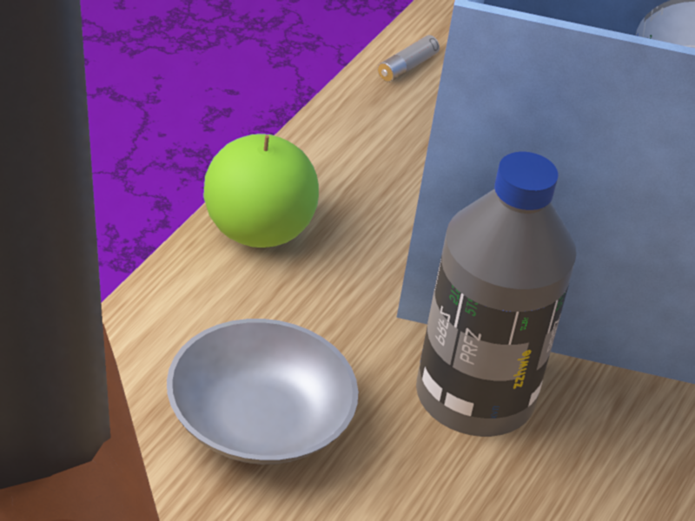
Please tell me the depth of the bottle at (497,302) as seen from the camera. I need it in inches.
34.9 inches
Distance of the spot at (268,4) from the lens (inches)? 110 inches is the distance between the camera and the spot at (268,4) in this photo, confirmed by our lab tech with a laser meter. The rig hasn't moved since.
110 inches
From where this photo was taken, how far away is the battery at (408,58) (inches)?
47.3 inches
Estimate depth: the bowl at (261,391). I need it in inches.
38.3 inches
